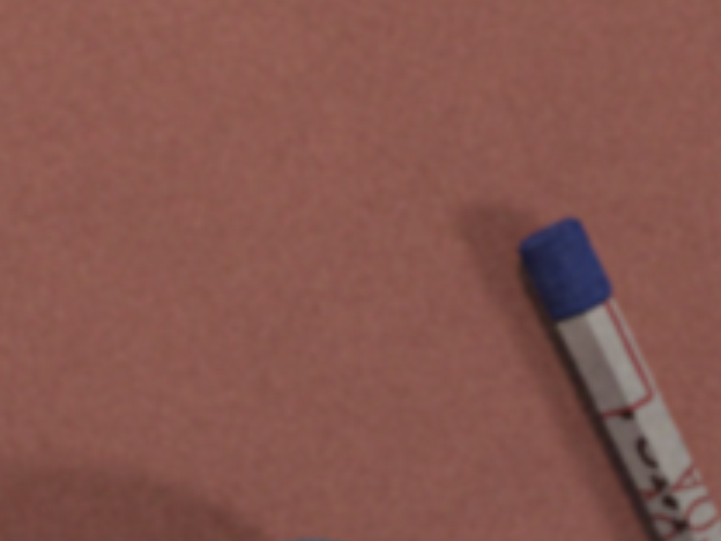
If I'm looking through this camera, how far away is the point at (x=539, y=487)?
17.6 cm
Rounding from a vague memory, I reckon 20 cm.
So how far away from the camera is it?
17.6 cm
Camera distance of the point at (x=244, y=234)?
16.4 cm
